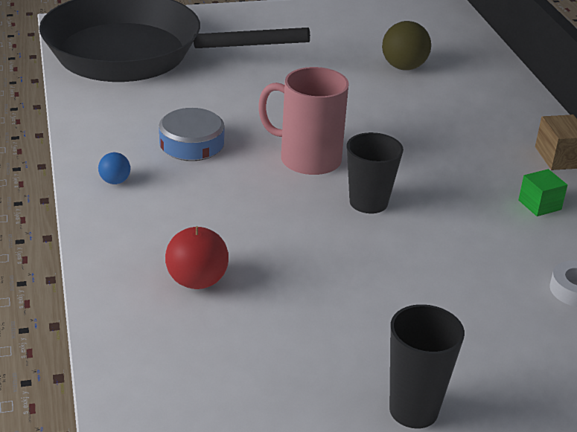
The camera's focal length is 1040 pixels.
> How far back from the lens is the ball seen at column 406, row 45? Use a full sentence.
The ball seen at column 406, row 45 has a depth from the camera of 151.5 centimeters.
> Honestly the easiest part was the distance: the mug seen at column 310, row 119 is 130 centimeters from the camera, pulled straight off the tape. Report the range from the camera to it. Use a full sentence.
The mug seen at column 310, row 119 has a depth from the camera of 130 centimeters.
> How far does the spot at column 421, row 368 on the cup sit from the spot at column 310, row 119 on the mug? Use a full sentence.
In the real scene, the spot at column 310, row 119 on the mug and the spot at column 421, row 368 on the cup are separated by 45.1 centimeters, point to point.
